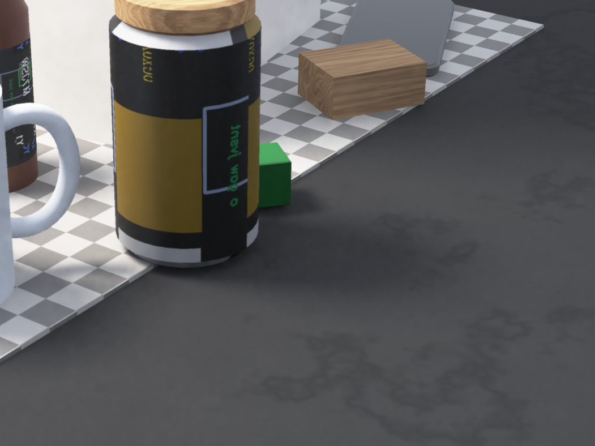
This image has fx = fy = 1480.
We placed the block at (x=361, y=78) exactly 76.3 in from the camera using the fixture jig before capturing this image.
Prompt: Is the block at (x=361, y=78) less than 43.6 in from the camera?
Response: No

